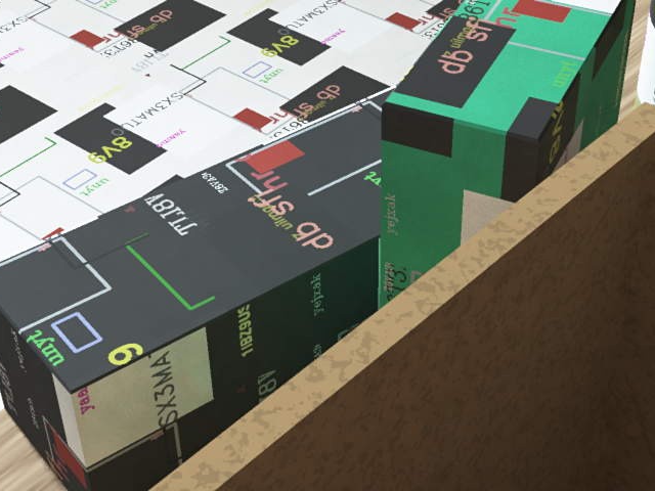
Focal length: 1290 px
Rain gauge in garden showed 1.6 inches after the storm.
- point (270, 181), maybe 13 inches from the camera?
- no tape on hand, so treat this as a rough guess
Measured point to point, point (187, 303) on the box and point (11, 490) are 3.8 inches apart.
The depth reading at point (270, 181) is 18.5 inches.
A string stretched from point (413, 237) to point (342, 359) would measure 3.7 inches.
